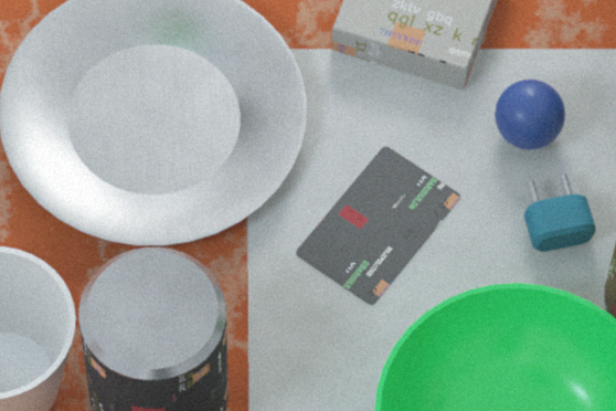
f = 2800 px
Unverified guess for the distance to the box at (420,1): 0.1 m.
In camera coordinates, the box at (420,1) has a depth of 1.6 m.
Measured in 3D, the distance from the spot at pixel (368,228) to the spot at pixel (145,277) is 0.2 m.
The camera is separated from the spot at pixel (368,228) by 1.6 m.
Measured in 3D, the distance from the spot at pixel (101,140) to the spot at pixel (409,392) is 0.2 m.
